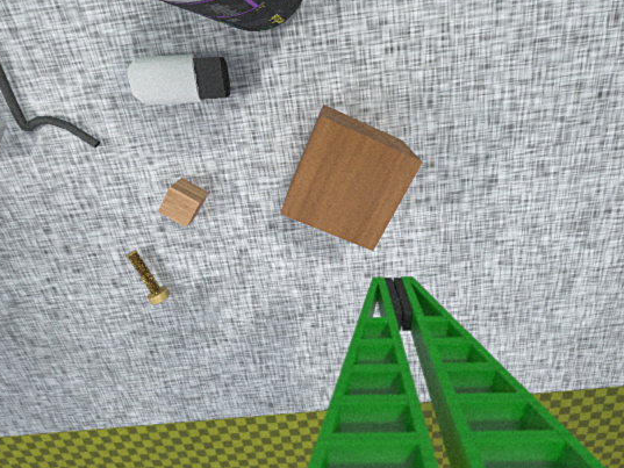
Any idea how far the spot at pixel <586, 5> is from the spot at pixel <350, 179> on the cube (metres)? 0.171 m.
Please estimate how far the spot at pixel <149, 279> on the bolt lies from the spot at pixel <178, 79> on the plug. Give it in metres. 0.147 m.
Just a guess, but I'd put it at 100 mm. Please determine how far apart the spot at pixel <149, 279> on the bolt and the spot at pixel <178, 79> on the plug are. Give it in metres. 0.147 m.
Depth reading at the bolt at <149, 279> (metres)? 0.28 m.
